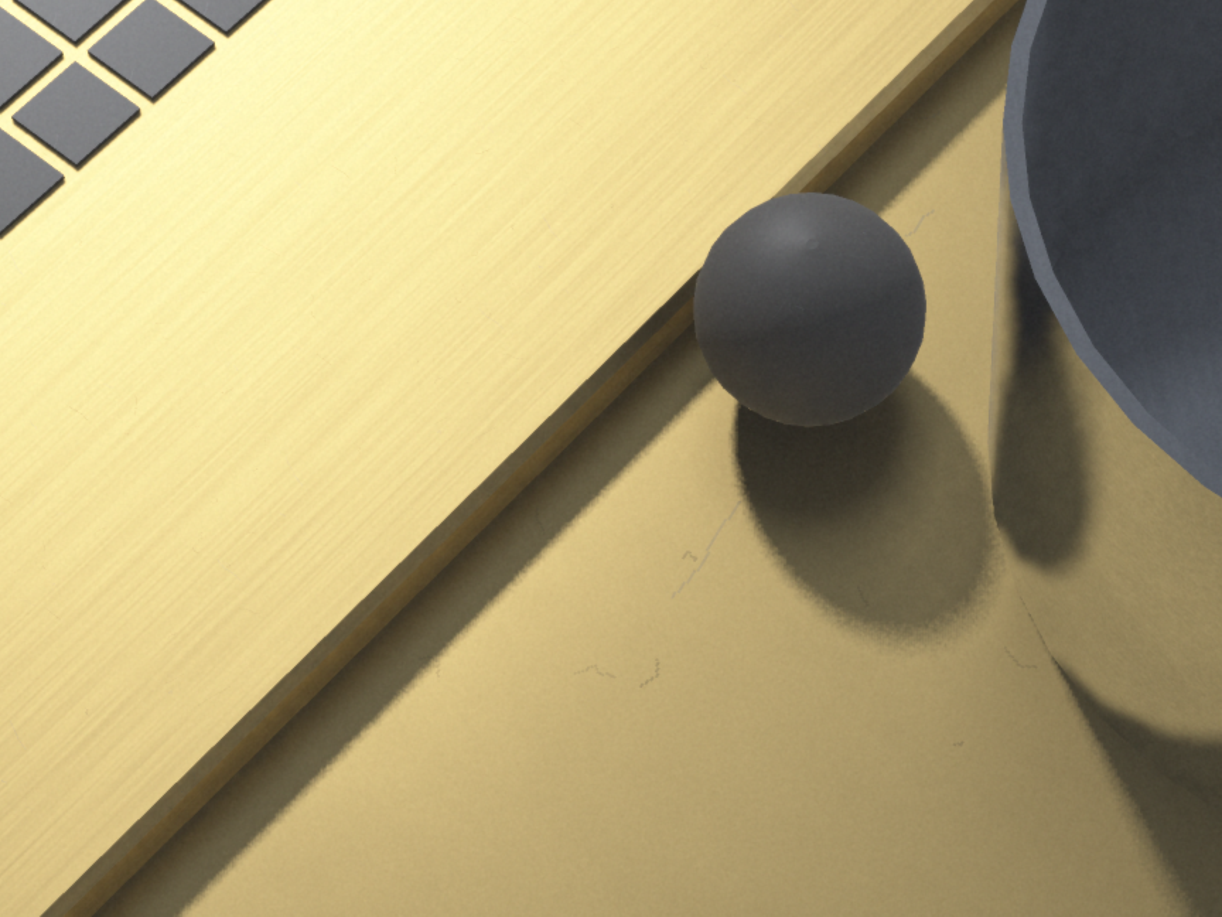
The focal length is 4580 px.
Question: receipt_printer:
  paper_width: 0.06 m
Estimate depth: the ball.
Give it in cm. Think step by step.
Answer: True span ≈ 3.9 cm
Opposite edges: (703, 355), (915, 264)
Apparent span = √((915 − 703)² + (355 − 264)²) = 231 px
Depth = focal length × true span / apparent span = 4580 × 3.9 / 231 = 77.3 cm
